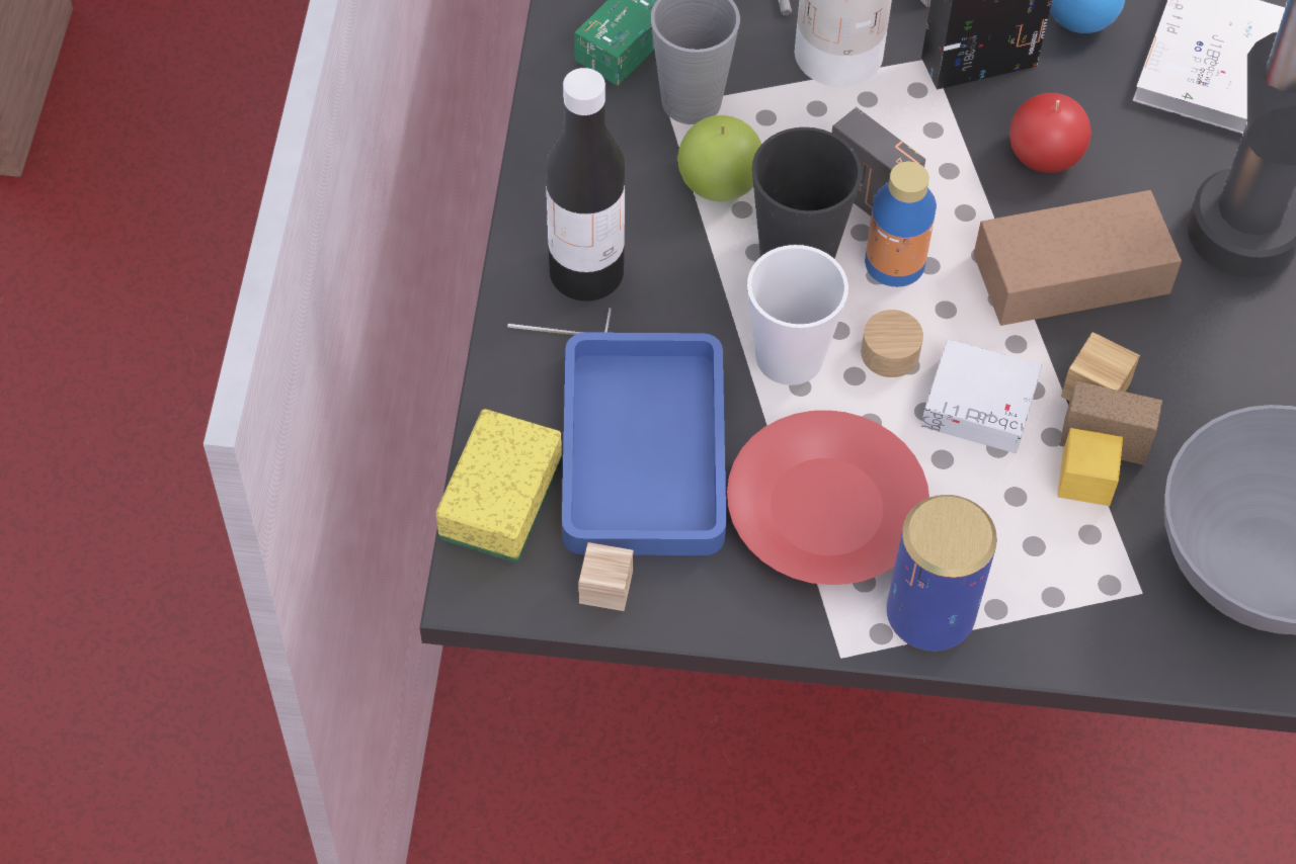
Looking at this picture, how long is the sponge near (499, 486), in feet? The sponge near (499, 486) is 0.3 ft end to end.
0.3 ft
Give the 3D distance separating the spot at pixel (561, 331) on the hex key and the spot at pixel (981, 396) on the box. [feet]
about 0.9 ft
